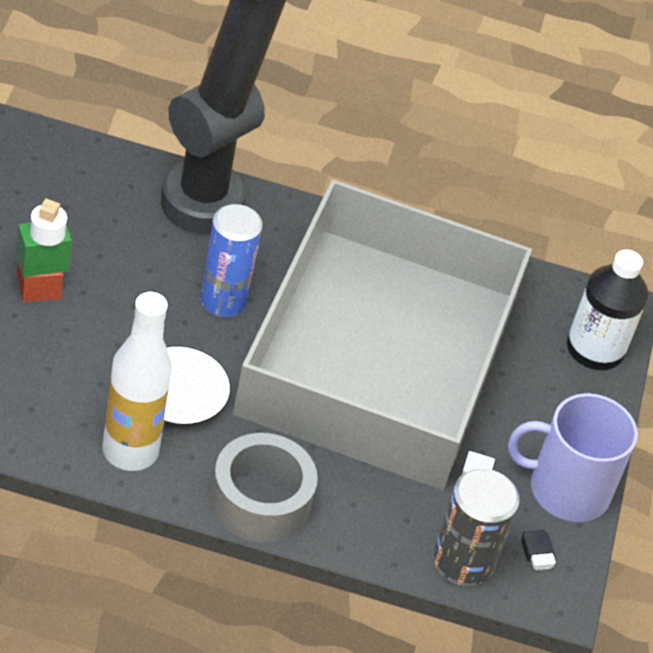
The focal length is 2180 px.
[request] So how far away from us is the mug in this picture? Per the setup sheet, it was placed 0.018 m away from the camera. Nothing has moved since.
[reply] Roughly 2.27 m. The 0.018 m figure must have the wrong number or unit.
